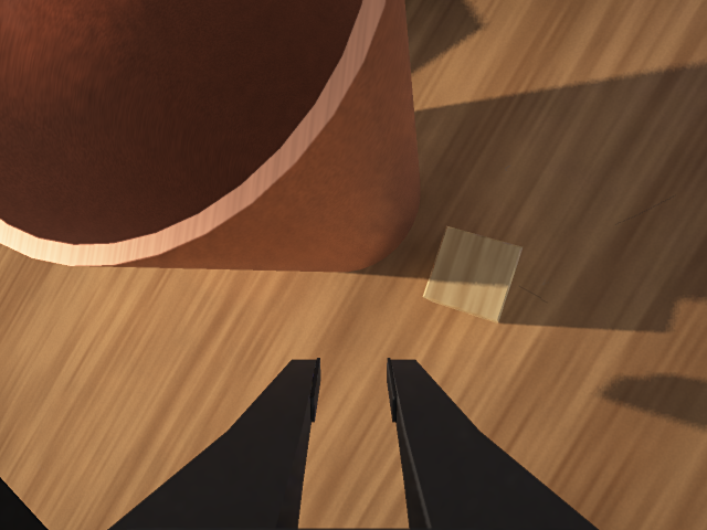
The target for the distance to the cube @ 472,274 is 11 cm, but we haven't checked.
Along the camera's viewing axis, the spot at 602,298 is 15 cm out.
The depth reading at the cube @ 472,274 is 14 cm.
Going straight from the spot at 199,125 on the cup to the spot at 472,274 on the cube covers 9 cm.
